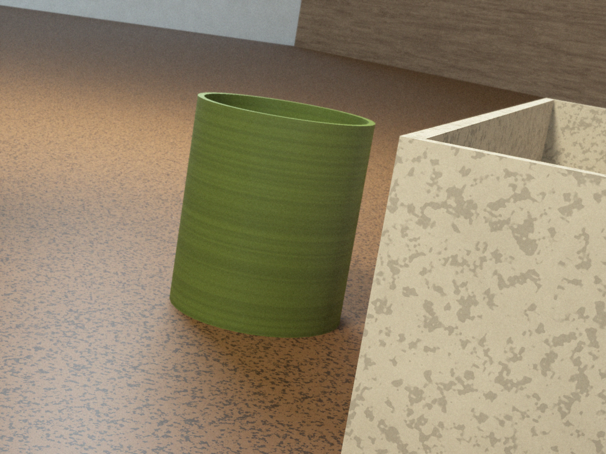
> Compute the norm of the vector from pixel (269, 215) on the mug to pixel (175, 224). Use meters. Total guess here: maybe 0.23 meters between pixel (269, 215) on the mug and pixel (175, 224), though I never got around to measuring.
0.212 metres
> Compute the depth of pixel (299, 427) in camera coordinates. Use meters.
0.355 metres
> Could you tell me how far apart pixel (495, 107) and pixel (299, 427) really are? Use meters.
2.202 metres
